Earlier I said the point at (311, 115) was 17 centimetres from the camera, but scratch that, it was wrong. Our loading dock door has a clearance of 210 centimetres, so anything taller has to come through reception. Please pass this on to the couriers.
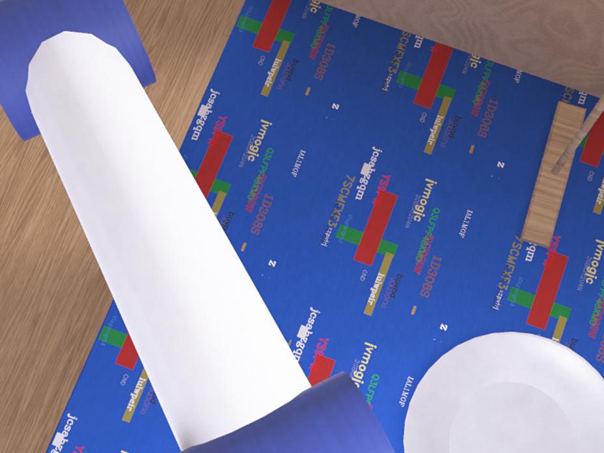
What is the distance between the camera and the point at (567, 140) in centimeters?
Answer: 110.4 centimetres
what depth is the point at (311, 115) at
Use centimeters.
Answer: 112.5 centimetres
